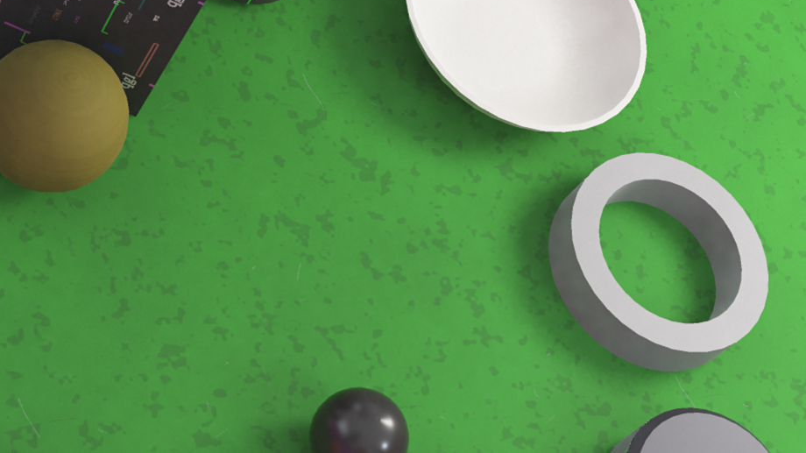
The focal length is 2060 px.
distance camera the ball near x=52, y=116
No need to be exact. 86cm.
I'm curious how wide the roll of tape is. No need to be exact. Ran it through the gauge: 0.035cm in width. I think there's been a mix-up: it looks like 10cm, not 0.035cm.
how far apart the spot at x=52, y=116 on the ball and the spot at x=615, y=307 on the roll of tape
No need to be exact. 28cm.
